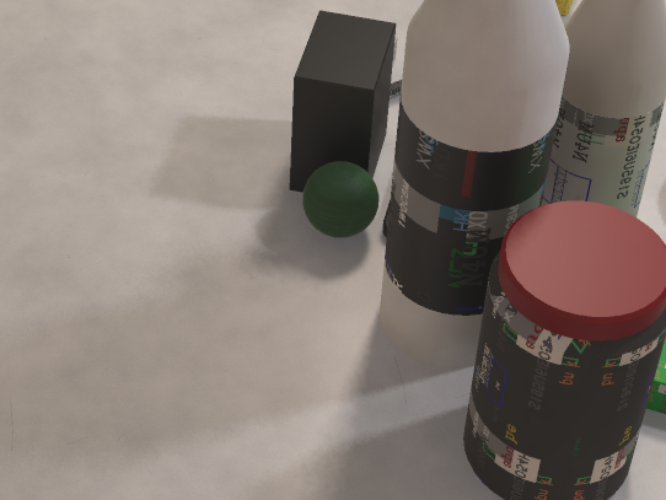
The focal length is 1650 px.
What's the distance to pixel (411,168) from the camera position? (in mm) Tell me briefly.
Roughly 790mm from the viewpoint.

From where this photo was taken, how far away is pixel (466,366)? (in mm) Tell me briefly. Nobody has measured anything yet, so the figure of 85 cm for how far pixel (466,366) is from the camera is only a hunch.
Roughly 865mm from the viewpoint.

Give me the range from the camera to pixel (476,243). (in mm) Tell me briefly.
Close to 801mm.

